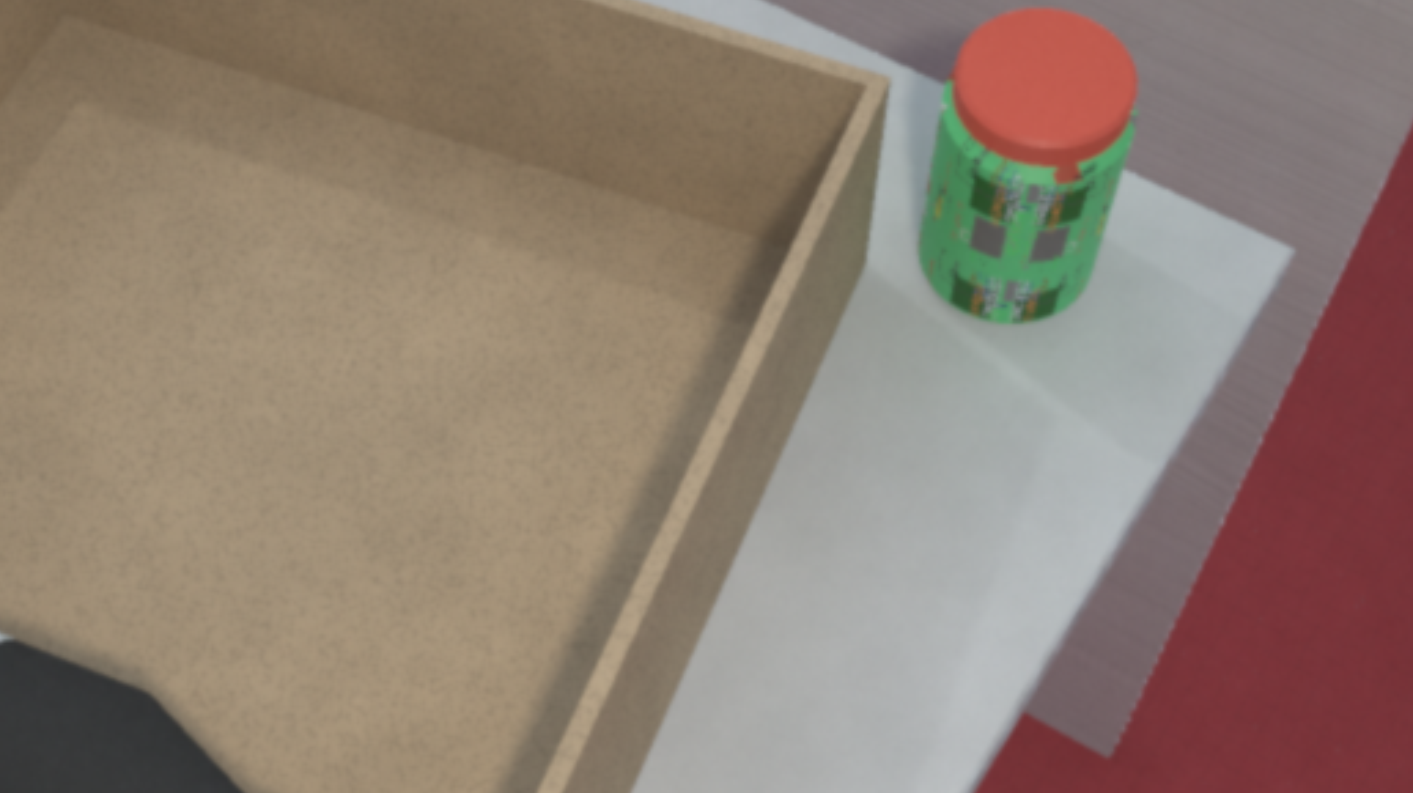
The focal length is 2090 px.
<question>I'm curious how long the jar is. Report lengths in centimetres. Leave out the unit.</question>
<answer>12.9</answer>
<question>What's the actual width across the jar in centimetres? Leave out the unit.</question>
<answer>7.2</answer>
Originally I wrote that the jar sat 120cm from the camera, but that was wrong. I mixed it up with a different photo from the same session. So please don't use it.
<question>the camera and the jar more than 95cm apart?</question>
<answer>No.</answer>
